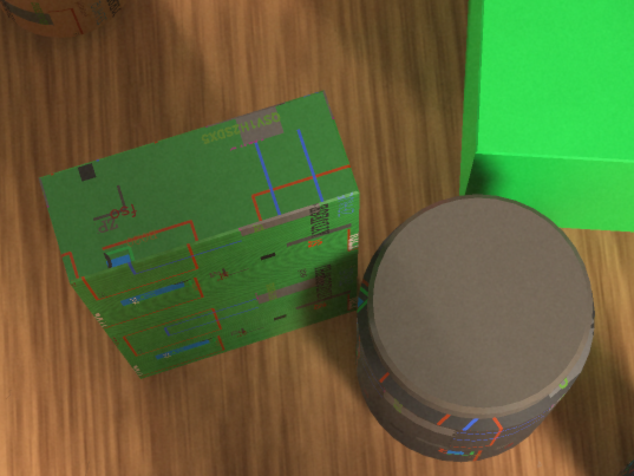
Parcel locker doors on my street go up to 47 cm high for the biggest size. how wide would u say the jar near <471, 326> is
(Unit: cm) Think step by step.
Depth ≈ 56.4 cm
Edge pixels: (356, 324), (592, 331)
Size in the image = √((592 - 356)² + (331 - 324)²) = 236 px
Focal length ≈ 1540 px
Physical size = depth · size in the image / focal length = 56.4 · 236 / 1540 = 8.6 cm
